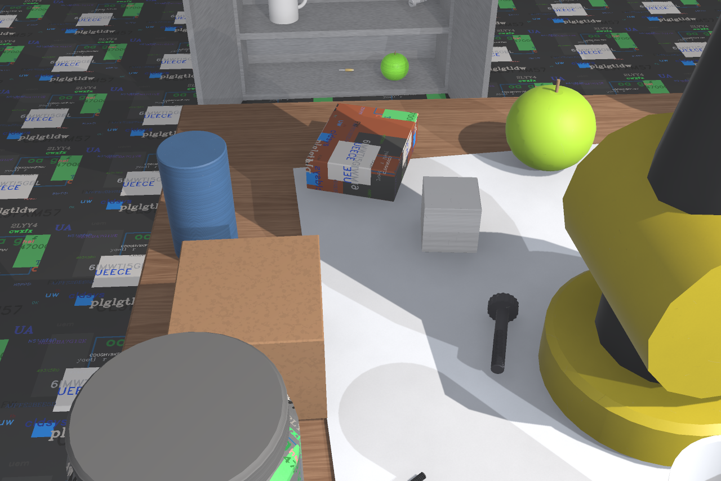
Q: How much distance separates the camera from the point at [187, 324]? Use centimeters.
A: 41 centimeters
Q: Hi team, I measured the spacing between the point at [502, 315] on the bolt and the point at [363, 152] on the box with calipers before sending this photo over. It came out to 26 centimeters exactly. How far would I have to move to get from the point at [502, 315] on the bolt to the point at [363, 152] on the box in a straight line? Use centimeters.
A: 26 centimeters
